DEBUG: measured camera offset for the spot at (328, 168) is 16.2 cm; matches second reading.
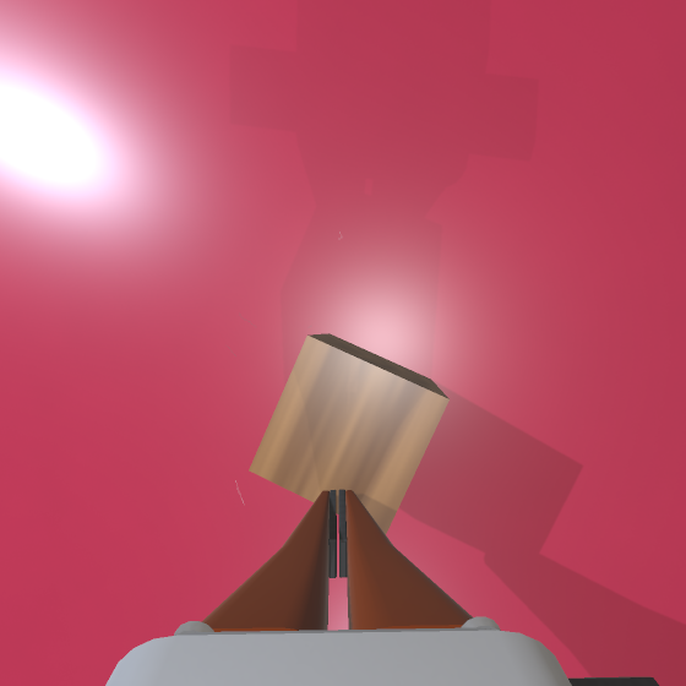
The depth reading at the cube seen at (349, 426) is 11.8 cm.
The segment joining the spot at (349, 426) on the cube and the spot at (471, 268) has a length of 8.4 cm.
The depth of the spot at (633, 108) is 14.9 cm.
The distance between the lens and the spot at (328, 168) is 16.2 cm.
